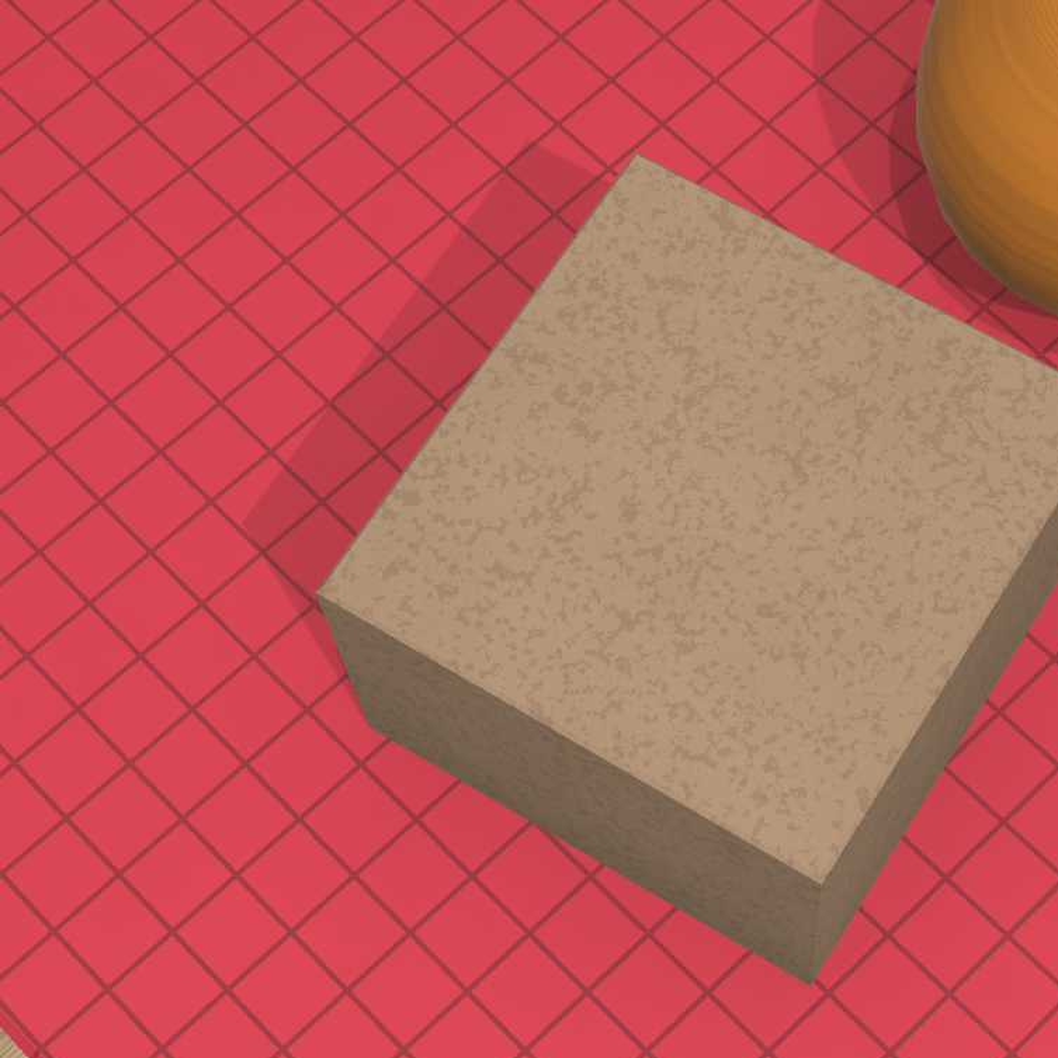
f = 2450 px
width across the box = 4 inches
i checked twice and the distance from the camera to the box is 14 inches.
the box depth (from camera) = 14 inches
